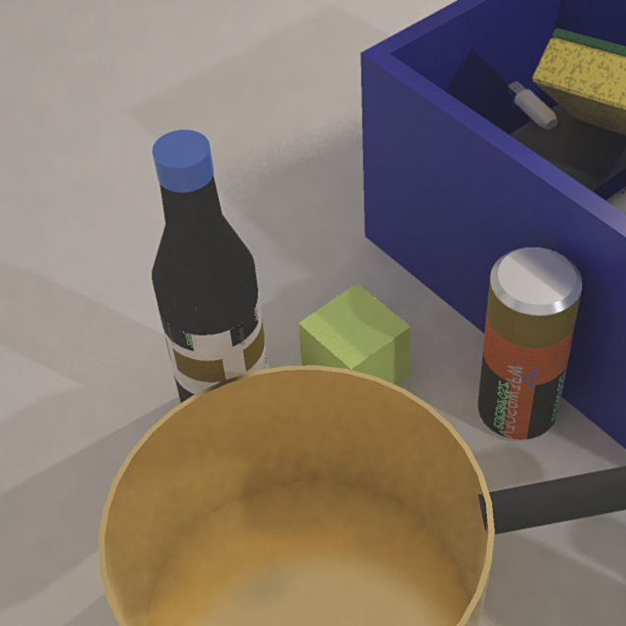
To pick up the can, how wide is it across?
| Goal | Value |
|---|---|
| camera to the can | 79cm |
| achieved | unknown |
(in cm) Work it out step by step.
Depth ≈ 68.5 cm
Edges: (485, 339), (569, 348)
Size in pixels = √((569 − 485)² + (348 − 339)²) = 84 px
Focal length ≈ 1140 px
Actual size = depth × size in pixels / focal length = 68.5 × 84 / 1140 = 5.0 cm
